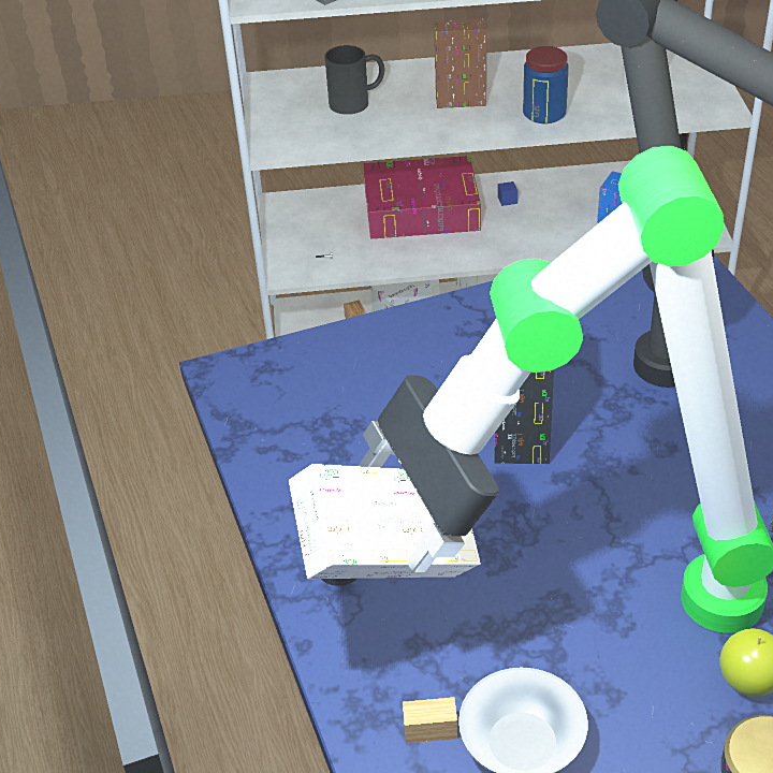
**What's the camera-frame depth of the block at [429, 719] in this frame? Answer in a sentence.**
It's roughly 123.9 centimeters from the lens.

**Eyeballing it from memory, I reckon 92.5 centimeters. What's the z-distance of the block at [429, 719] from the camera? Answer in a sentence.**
That's 123.9 centimeters.

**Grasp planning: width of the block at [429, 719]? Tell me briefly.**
Probably around 4.9 centimeters.

